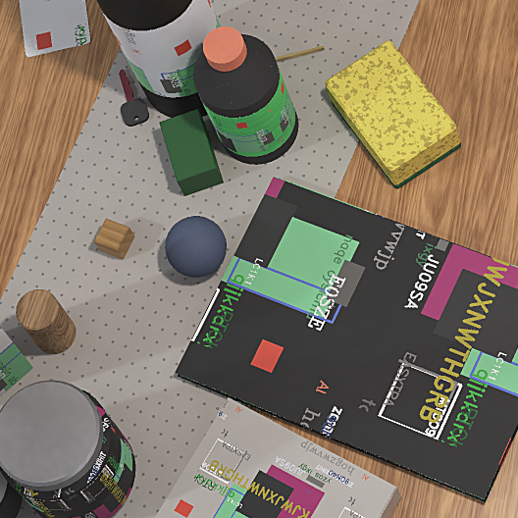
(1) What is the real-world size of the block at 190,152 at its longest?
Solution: About 0.06 metres.
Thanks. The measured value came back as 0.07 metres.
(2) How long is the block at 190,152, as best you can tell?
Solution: 0.07 metres.
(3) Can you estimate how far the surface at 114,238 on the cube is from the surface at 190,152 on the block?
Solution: About 0.1 metres.
